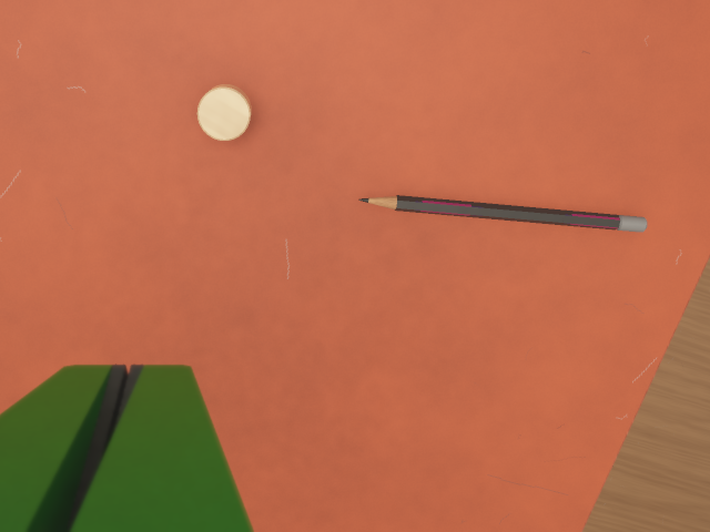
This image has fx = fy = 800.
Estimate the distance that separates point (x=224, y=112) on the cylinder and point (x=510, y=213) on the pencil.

Approximately 14 cm

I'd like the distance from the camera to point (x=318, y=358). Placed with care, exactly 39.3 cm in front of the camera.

39.3 cm

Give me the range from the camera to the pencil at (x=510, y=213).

Approximately 37.6 cm

